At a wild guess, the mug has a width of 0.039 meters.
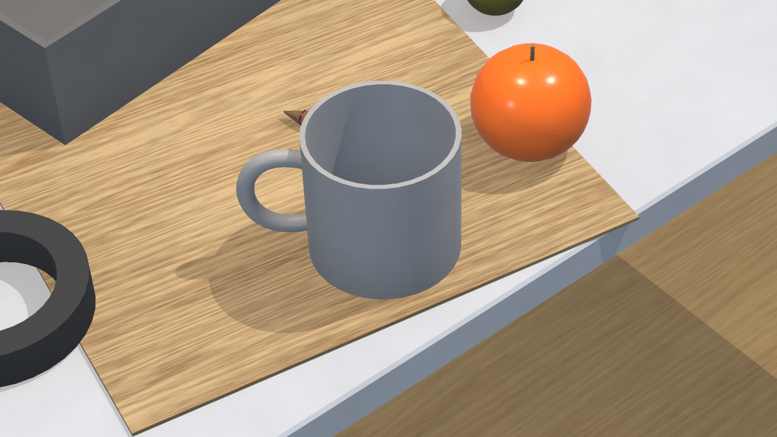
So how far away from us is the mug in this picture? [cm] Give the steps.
Actual size ≈ 11.5 cm
Edges: (302, 122), (459, 251)
Size in the image = sqrt((459 - 302)^2 + (251 - 122)^2) = 203 px
Focal length ≈ 1760 px
Depth = focal length * actual size / size in the image = 1760 * 11.5 / 203 = 99.7 cm
